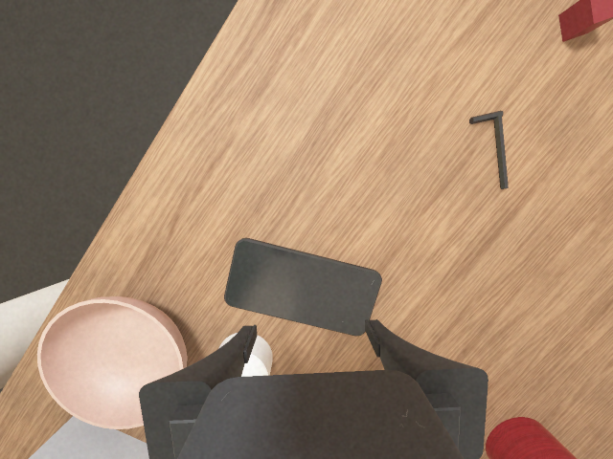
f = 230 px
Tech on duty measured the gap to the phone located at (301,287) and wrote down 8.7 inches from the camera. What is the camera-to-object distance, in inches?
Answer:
8.7
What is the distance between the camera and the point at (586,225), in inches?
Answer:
8.7
